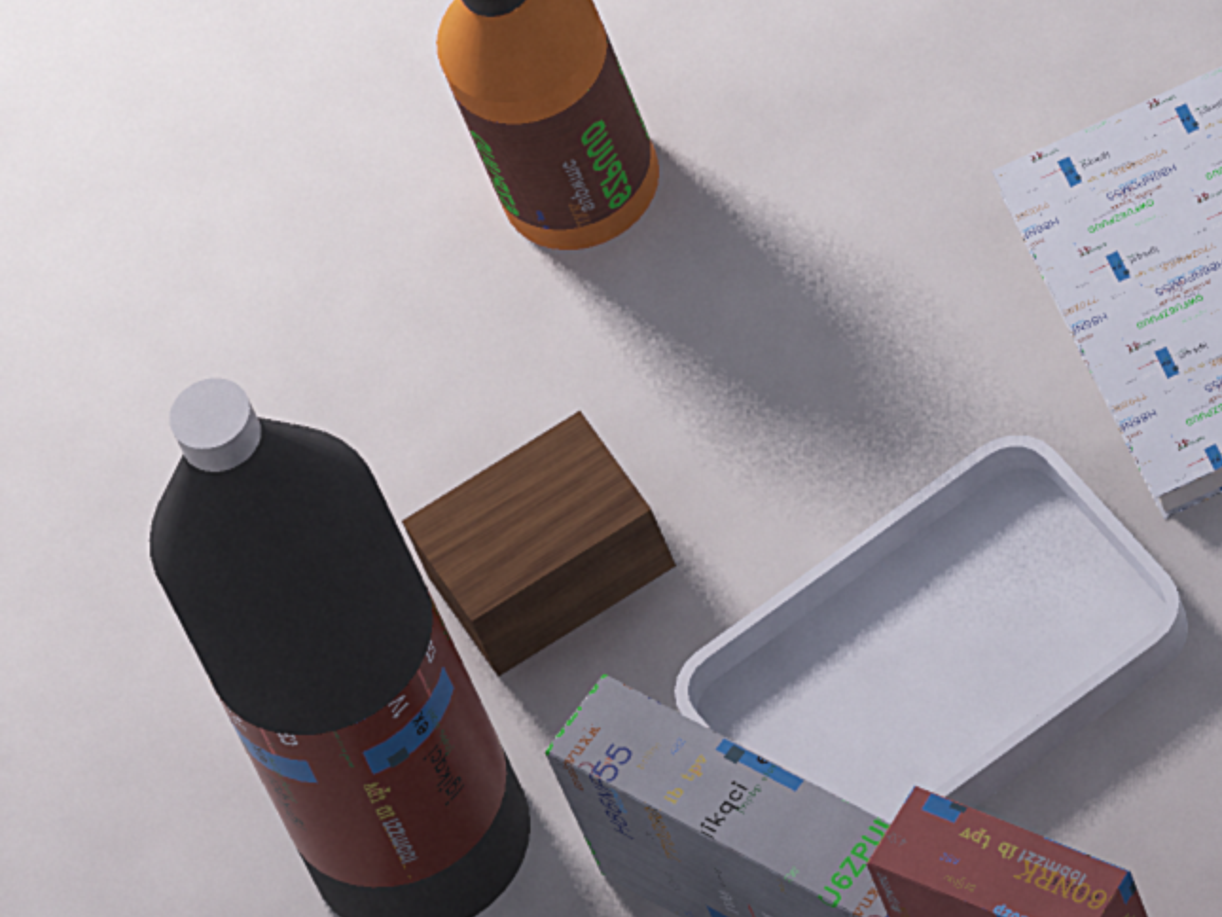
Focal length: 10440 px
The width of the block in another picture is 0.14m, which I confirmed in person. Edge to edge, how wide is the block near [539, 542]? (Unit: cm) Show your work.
Distance ≈ 403.8 cm
Opposite edges: (445, 601), (631, 485)
Size in pixels = √((631 - 445)² + (601 - 485)²) = 219 px
Real size = distance · size in pixels / focal length = 403.8 · 219 / 10440 = 8.5 cm
